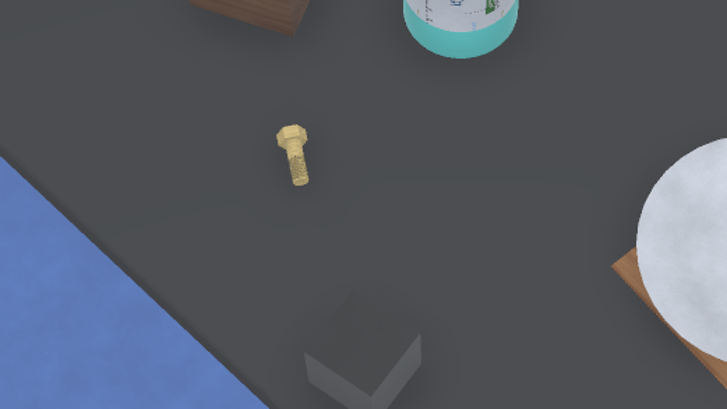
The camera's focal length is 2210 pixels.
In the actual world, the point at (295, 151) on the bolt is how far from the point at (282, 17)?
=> ~11cm.
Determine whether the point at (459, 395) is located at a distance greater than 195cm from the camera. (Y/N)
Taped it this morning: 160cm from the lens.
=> N.
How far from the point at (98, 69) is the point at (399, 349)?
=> ~35cm.
